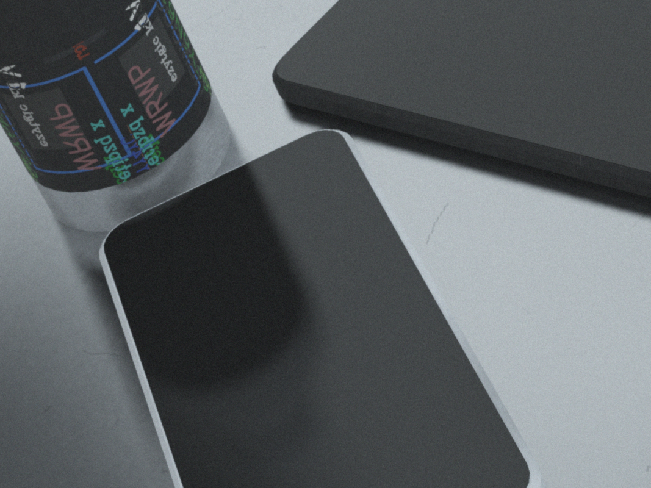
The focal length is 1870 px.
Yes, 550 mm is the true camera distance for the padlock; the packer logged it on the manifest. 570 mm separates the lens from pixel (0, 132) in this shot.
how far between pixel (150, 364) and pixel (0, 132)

~143 mm

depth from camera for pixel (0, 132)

570 mm

